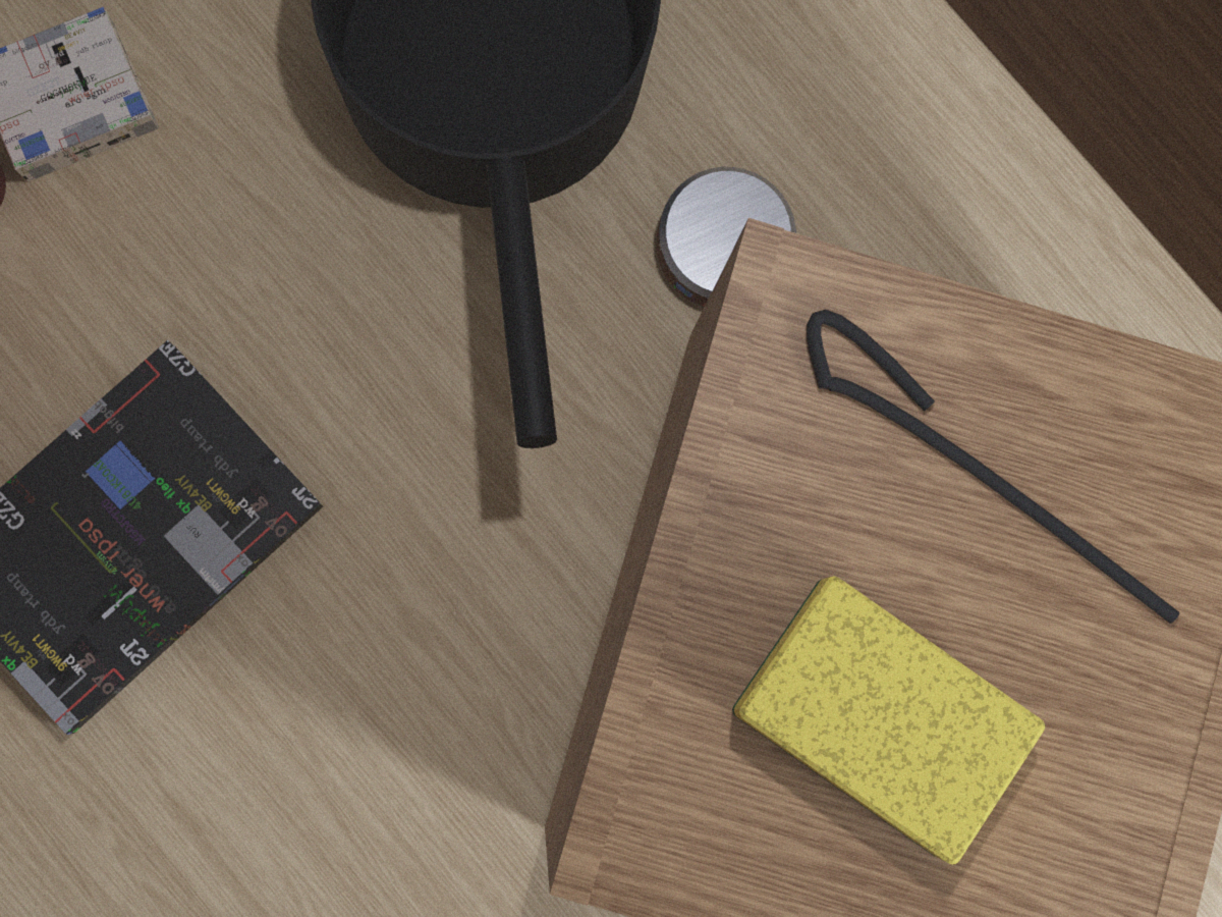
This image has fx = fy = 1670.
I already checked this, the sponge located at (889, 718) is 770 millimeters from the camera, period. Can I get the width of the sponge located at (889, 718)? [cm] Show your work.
Distance from the camera ≈ 77.0 cm (your figure)
Opposite edges: (840, 789), (939, 648)
Span in pixels = √((939 - 840)² + (789 - 648)²) = 172 px
True span = distance from the camera · span in pixels / focal length = 77.0 · 172 / 1670 = 7.9 cm
